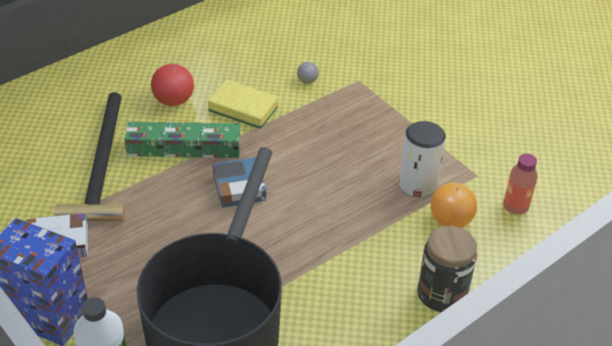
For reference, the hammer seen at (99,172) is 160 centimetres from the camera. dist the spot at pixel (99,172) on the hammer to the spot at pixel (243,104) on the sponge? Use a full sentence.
Between the spot at pixel (99,172) on the hammer and the spot at pixel (243,104) on the sponge, the distance is 30 centimetres.

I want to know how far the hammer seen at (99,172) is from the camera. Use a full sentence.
In camera coordinates, the hammer seen at (99,172) has a depth of 160 centimetres.

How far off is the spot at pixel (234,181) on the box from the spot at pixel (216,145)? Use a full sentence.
Measured point to point, the spot at pixel (234,181) on the box and the spot at pixel (216,145) are 10 centimetres apart.

